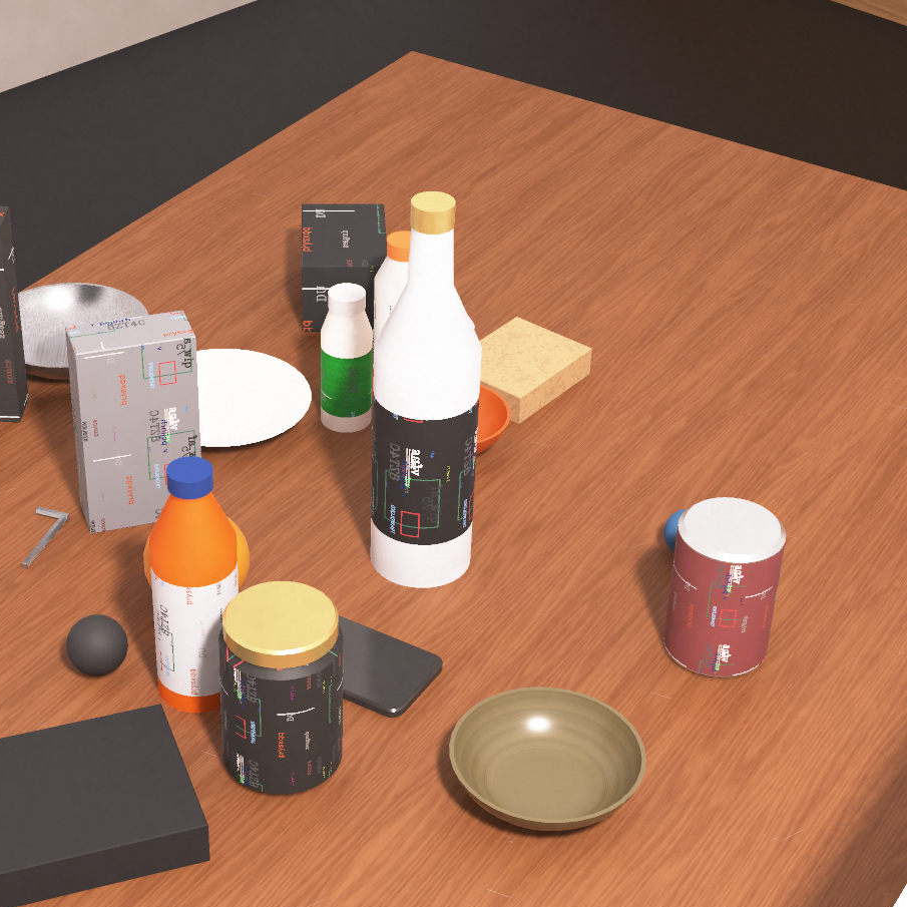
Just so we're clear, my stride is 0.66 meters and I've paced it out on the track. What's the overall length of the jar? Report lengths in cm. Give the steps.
Depth ≈ 129.8 cm
Edge pixels: (281, 581), (281, 793)
Apparent size = 793 − 581 = 212 px
Focal length ≈ 2010 px
Real size = depth × apparent size / focal length = 129.8 × 212 / 2010 = 13.7 cm
